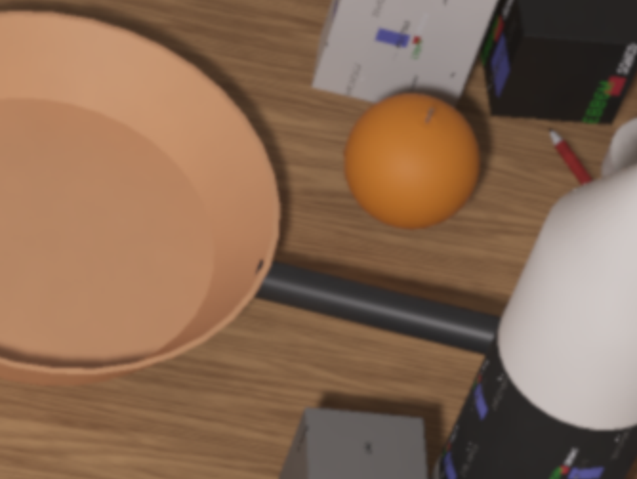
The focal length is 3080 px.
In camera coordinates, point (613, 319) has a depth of 1.38 metres.
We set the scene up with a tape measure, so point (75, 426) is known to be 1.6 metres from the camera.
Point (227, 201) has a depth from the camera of 1.69 metres.
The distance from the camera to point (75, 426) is 1.6 metres.
